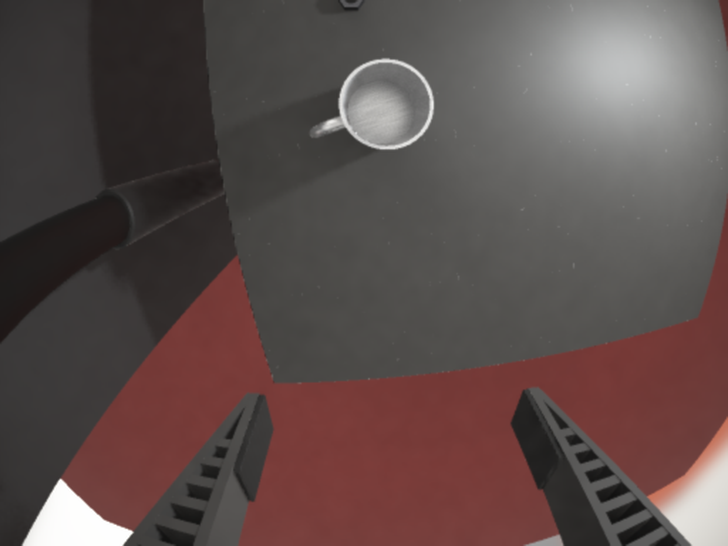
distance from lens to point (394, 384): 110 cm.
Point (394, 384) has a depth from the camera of 110 cm.
